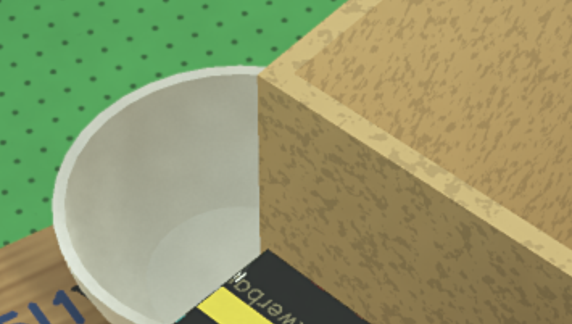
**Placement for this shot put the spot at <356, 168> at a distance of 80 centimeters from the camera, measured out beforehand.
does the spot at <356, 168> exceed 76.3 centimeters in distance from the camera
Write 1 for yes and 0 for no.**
1

